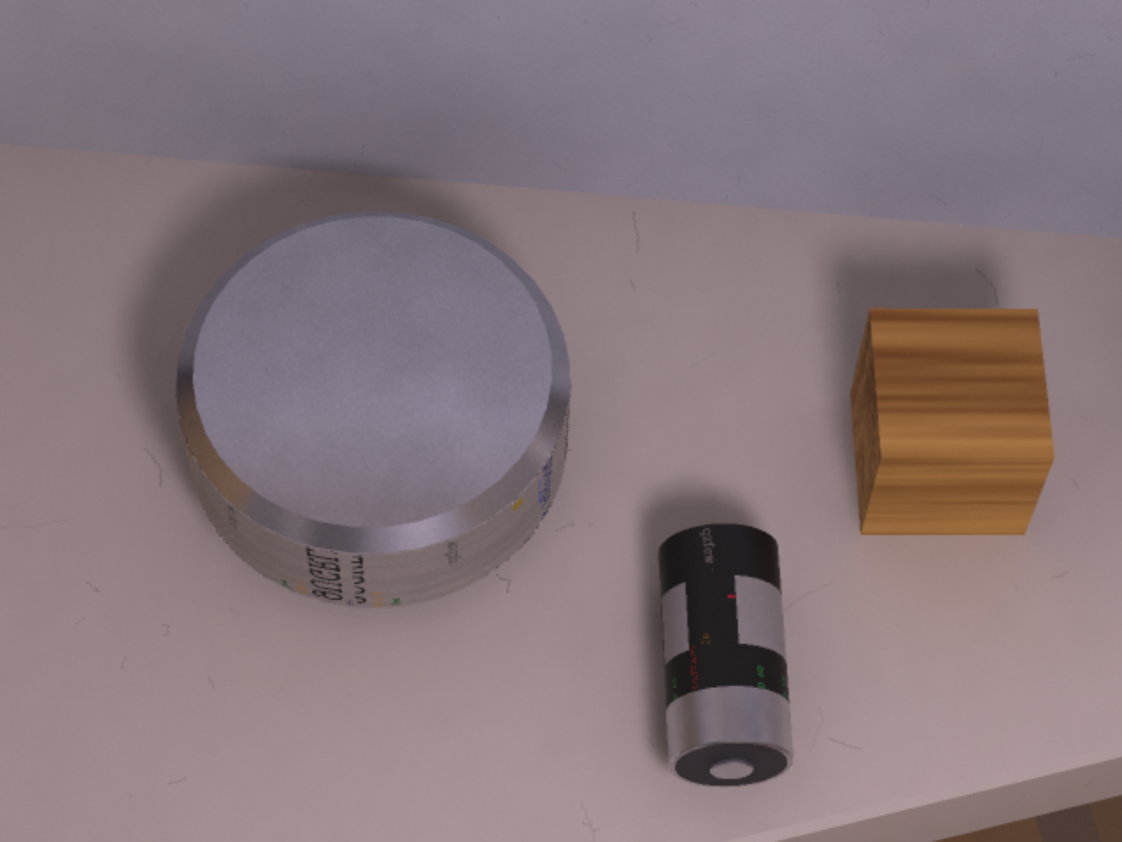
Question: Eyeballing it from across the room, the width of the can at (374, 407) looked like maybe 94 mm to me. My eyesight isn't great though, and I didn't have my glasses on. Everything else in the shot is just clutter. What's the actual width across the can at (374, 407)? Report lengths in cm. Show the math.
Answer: Depth: about 58.2 cm
Endpoints: (179, 409), (568, 409)
Size in the image = 568 - 179 = 389 px
Focal length: about 2720 px
Actual size = depth * size in the image / focal length = 58.2 * 389 / 2720 = 8.3 cm
